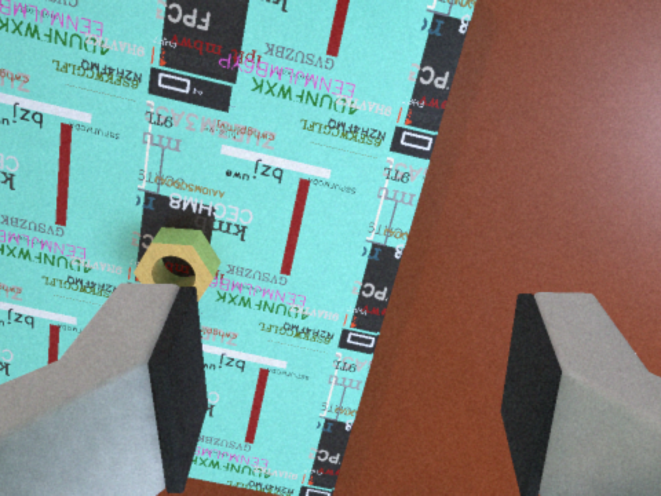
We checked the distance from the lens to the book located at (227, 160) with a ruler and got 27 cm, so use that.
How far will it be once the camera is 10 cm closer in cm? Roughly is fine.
17 cm
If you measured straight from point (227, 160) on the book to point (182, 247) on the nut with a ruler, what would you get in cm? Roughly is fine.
4 cm
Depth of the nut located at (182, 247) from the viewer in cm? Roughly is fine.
27 cm
